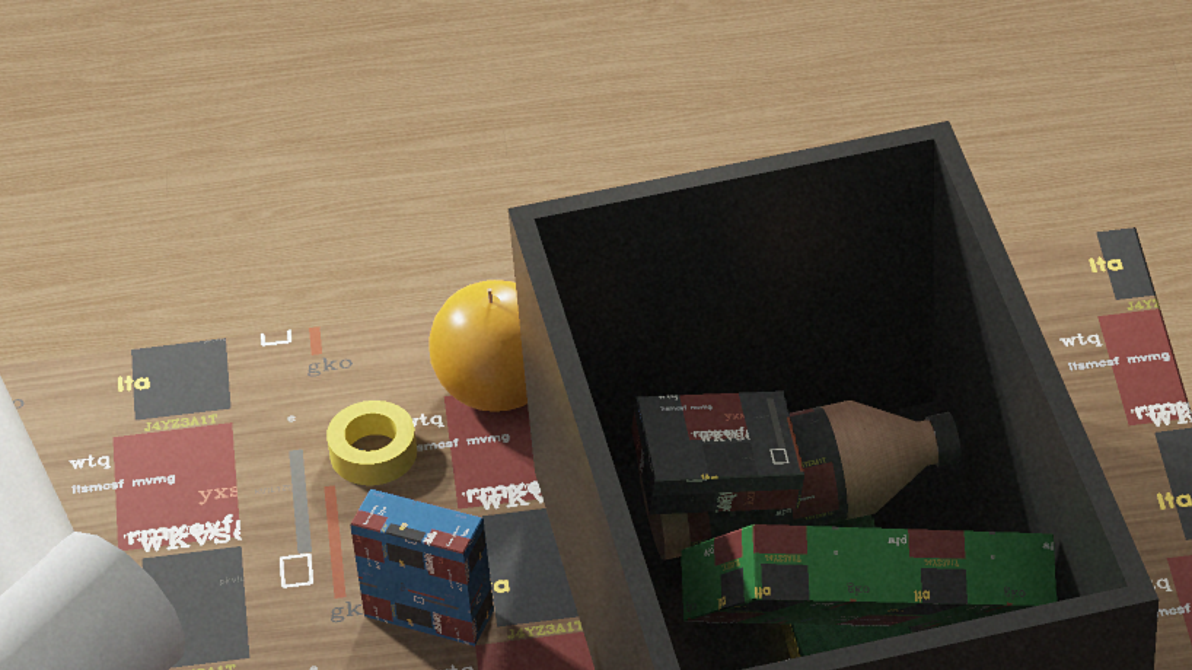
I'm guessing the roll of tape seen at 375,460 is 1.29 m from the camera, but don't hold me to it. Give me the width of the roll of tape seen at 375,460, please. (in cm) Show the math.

Depth ≈ 242.1 cm
Endpoints: (330, 448), (413, 437)
Apparent size = √((413 - 330)² + (448 - 437)²) = 84 px
Focal length ≈ 3990 px
Real size = depth · apparent size / focal length = 242.1 · 84 / 3990 = 5.1 cm
